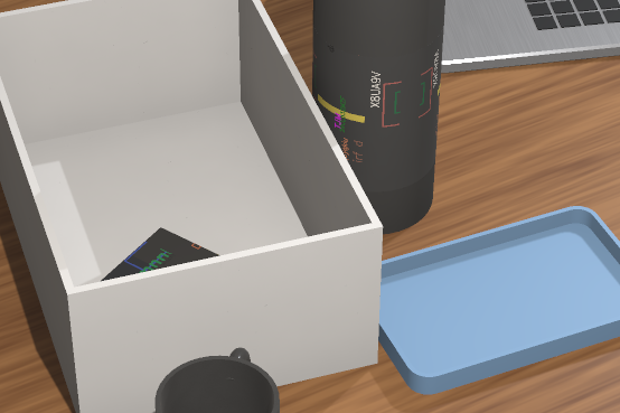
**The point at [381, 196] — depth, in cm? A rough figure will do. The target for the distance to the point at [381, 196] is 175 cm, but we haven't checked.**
135 cm

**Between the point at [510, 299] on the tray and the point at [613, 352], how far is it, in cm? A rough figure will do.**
8 cm

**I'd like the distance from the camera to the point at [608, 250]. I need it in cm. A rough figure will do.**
136 cm

